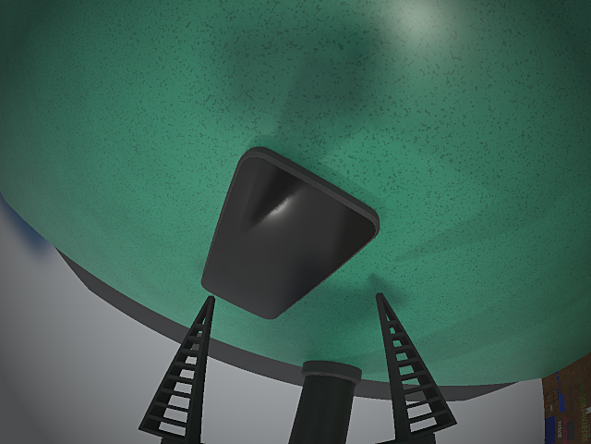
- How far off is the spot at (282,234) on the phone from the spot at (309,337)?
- Approximately 160 mm
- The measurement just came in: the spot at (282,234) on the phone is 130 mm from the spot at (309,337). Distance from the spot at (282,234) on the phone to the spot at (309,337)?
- 130 mm
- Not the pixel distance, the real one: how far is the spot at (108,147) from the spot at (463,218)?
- Approximately 177 mm
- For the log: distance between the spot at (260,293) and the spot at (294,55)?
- Approximately 126 mm
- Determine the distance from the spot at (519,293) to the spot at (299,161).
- Approximately 154 mm
